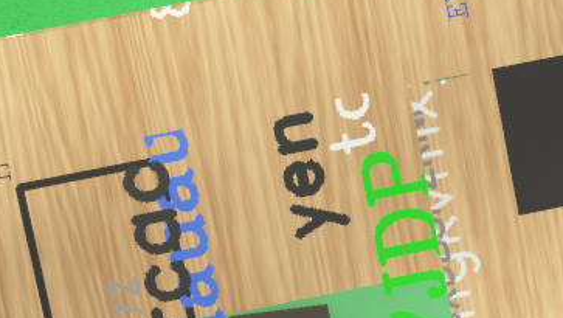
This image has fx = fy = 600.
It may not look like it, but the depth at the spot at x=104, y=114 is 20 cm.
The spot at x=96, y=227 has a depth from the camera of 20 cm.
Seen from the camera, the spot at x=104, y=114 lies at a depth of 20 cm.
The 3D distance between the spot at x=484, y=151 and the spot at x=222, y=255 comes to 9 cm.
